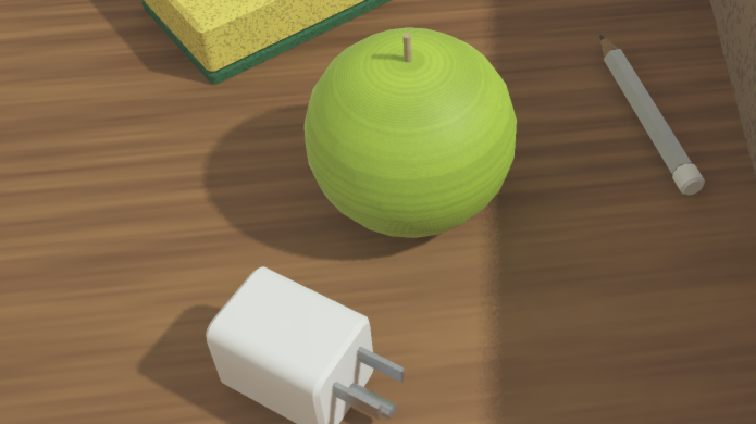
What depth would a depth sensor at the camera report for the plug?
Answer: ~10.2 inches
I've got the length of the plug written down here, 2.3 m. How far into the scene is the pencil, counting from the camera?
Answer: ~14 inches
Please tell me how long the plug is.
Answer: About 2.3 inches, going by the photo. Is 2.3 m a typo?
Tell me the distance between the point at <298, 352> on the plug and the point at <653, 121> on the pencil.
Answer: ~6.5 inches
